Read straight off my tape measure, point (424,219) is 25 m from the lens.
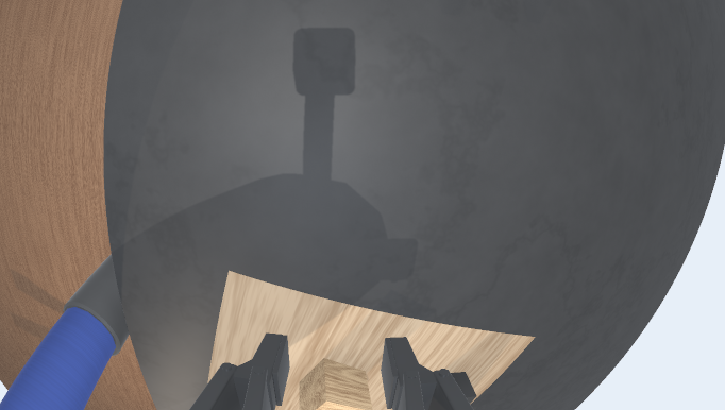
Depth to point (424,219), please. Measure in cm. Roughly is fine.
That 25 m doesn't fit this picture. I'd estimate 25 cm.
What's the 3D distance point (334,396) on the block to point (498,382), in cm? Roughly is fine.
30 cm
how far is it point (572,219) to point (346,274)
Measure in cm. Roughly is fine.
26 cm
